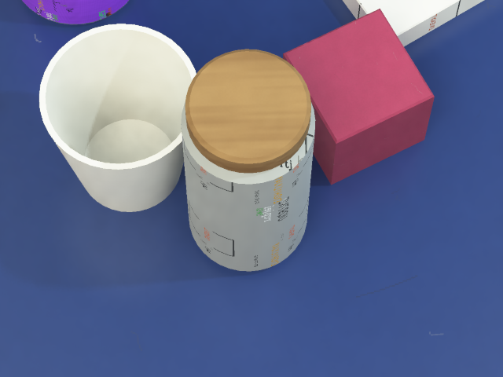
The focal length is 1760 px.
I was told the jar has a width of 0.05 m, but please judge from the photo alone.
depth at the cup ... 0.94 m.
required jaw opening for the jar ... 0.06 m.
